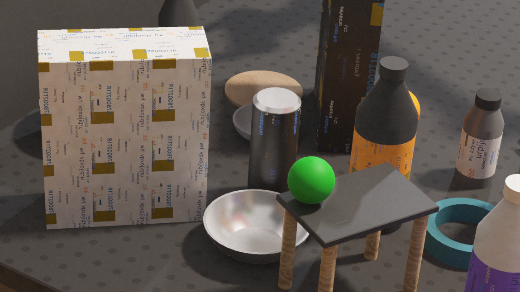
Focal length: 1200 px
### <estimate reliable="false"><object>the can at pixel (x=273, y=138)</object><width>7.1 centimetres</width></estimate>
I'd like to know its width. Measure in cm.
5.2

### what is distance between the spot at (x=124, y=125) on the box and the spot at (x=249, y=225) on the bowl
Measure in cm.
18.4

